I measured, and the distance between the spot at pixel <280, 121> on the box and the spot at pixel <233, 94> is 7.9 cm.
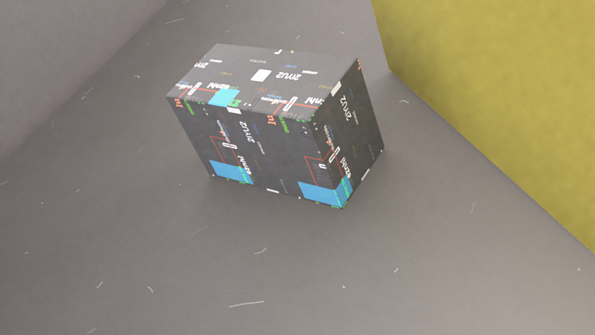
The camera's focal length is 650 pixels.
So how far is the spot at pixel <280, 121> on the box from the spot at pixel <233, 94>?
7.9 cm
